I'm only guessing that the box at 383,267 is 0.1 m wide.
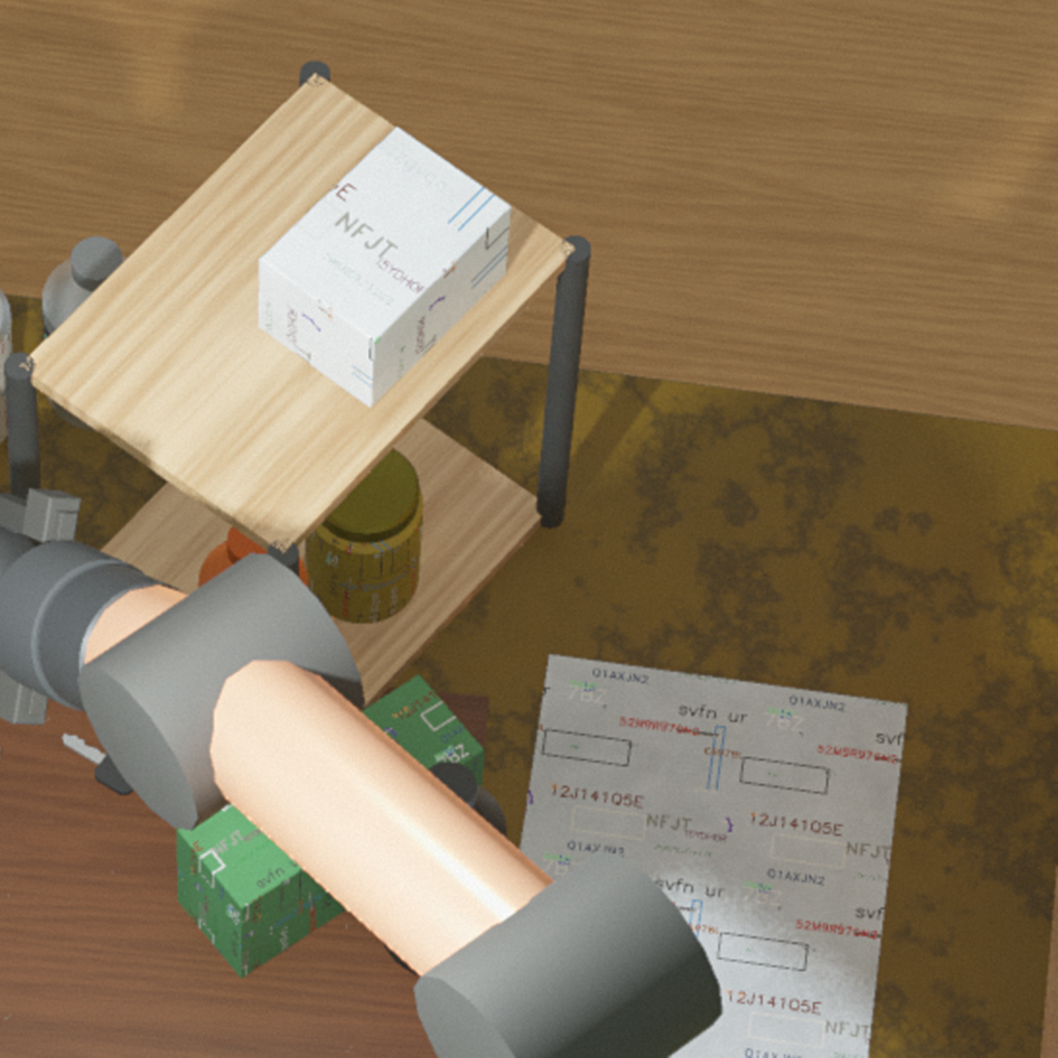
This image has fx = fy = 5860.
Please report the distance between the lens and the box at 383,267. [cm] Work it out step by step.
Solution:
Physical span ≈ 13.4 cm
Edge pixels: (296, 352), (470, 177)
Apparent span = √((470 − 296)² + (352 − 177)²) = 247 px
Distance from the camera = focal length × physical span ÷ apparent span = 5860 × 13.4 ÷ 247 = 317.9 cm
